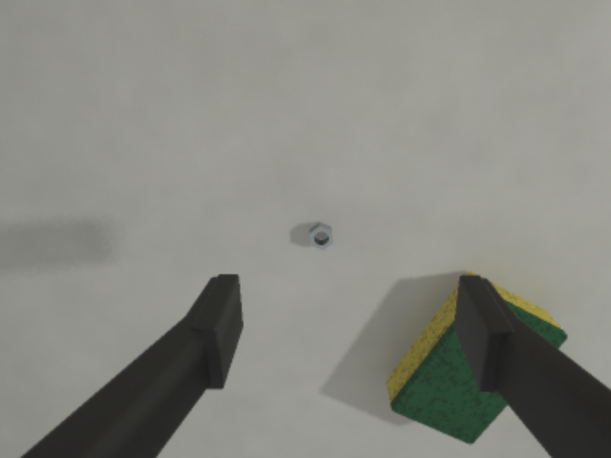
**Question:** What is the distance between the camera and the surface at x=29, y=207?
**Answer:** 253 millimeters.

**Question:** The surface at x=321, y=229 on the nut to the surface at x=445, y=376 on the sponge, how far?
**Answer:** 115 millimeters.

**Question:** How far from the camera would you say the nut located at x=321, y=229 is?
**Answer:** 247 millimeters.

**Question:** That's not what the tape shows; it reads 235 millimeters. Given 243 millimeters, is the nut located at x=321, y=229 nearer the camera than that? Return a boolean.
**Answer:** True

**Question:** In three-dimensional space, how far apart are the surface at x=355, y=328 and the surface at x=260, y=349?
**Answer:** 60 millimeters.

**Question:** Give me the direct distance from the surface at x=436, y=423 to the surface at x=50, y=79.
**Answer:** 278 millimeters.

